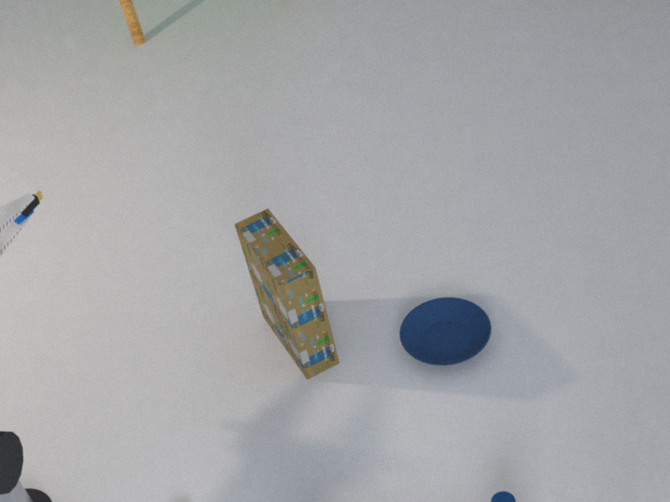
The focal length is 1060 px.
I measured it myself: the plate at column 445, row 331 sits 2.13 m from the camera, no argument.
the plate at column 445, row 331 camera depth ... 2.13 m
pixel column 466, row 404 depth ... 1.99 m
